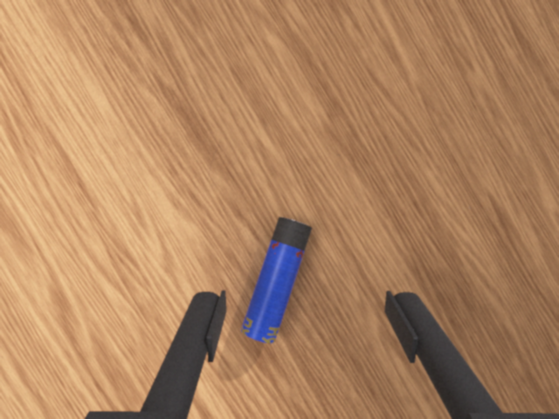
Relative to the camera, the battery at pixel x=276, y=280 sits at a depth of 20 cm.
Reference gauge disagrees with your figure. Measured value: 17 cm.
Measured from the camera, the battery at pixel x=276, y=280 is 17 cm away.
